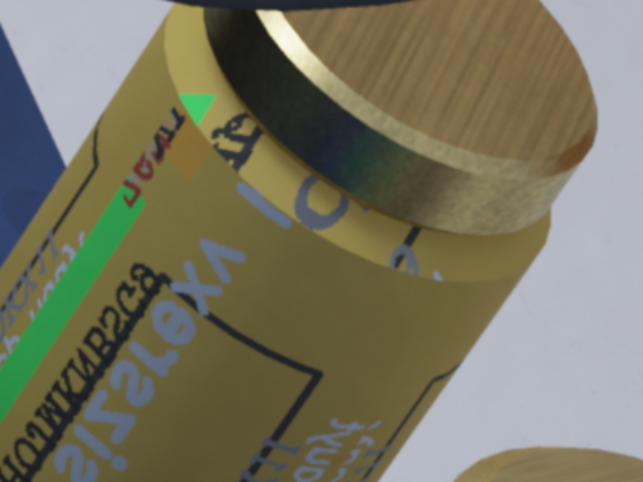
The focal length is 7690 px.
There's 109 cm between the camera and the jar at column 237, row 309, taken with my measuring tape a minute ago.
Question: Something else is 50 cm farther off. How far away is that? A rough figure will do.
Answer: Going by the figure you gave, it's 159 cm.

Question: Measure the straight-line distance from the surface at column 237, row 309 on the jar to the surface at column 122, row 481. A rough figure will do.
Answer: 4 cm

